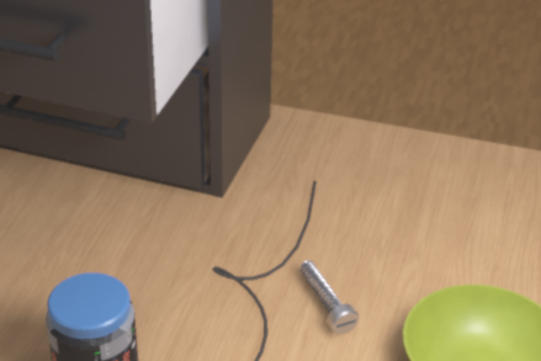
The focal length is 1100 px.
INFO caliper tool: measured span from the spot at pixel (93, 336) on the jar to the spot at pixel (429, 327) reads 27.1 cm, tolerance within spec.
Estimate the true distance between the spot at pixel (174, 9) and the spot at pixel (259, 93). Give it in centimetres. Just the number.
23.4

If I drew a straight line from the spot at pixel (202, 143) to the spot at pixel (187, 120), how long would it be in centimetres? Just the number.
3

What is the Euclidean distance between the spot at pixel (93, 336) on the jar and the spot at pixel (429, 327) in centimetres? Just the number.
27.1

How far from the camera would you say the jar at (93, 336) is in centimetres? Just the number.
79

